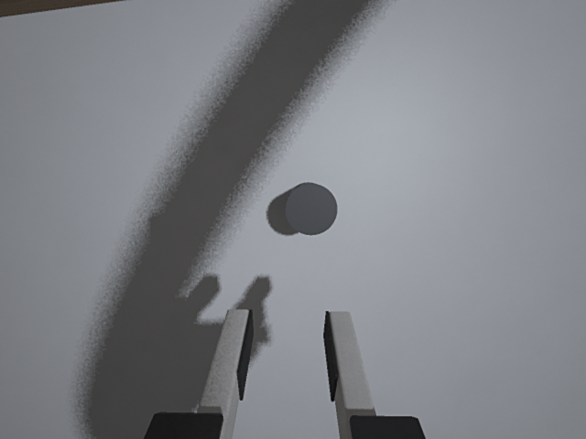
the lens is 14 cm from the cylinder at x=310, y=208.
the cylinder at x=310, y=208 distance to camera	14 cm
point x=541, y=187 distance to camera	17 cm
